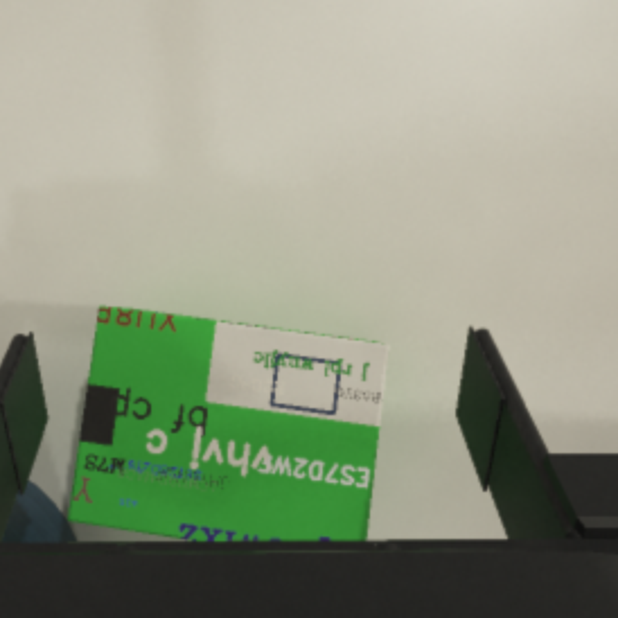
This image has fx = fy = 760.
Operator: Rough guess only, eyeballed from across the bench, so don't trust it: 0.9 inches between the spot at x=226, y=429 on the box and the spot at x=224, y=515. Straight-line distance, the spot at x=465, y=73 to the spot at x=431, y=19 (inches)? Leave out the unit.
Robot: 0.8
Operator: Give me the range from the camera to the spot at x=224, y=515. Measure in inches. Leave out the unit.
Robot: 7.3
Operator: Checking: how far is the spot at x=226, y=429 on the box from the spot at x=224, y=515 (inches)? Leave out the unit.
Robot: 0.8
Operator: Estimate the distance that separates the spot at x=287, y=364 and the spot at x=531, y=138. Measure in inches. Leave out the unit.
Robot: 4
